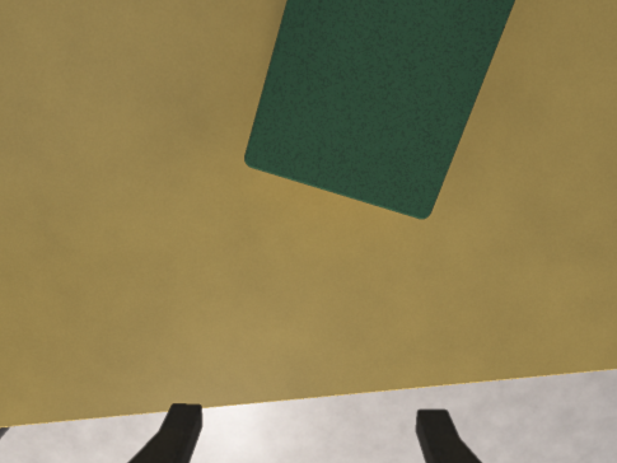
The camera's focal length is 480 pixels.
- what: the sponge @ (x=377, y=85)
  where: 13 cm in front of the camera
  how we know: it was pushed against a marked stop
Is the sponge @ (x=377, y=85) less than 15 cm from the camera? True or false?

True

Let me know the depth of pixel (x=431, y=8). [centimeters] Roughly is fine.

Approx. 12 cm

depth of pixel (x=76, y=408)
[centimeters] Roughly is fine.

Approx. 20 cm

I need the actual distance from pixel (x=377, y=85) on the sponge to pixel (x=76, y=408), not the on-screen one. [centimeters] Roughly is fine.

Approx. 17 cm

